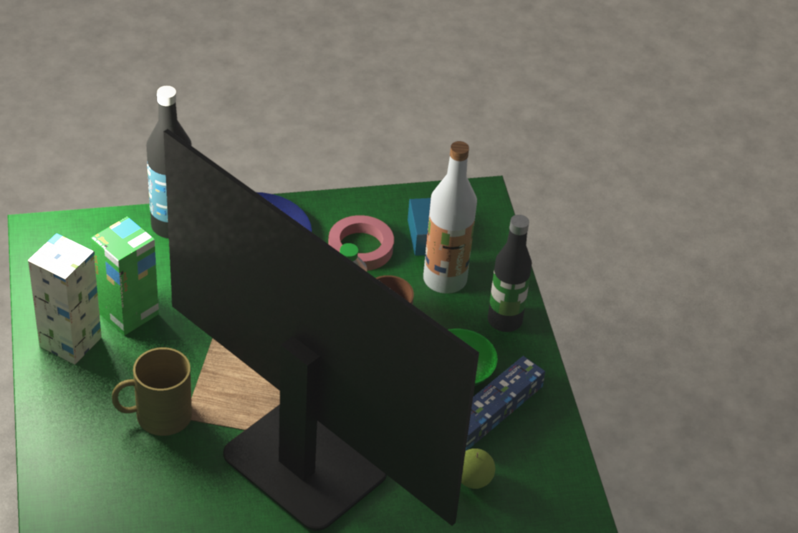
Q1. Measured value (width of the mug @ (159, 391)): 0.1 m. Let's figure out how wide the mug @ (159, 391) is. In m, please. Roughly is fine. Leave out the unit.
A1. 0.1

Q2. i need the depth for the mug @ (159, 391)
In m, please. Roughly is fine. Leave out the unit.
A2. 2.3

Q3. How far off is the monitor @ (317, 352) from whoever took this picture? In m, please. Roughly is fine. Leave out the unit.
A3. 2.2

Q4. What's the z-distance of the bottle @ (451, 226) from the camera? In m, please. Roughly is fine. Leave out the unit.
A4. 2.5

